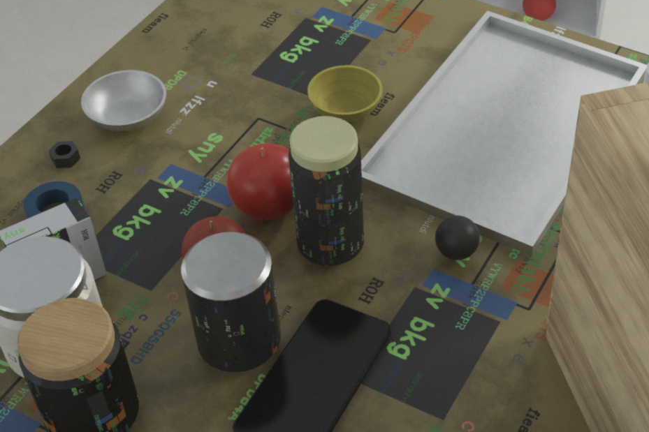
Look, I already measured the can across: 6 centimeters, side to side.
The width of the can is 6 centimeters.
